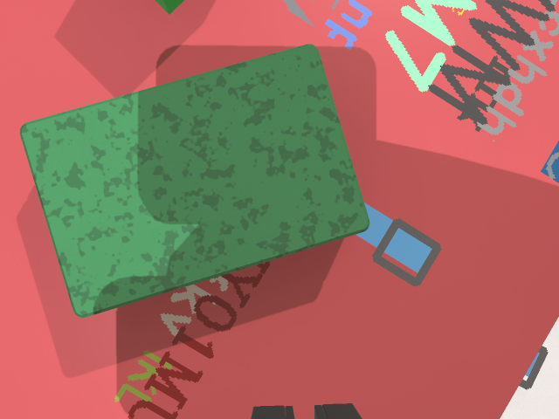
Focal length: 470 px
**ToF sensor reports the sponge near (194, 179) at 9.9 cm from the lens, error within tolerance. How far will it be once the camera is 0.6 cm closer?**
That comes to 9.3 cm.

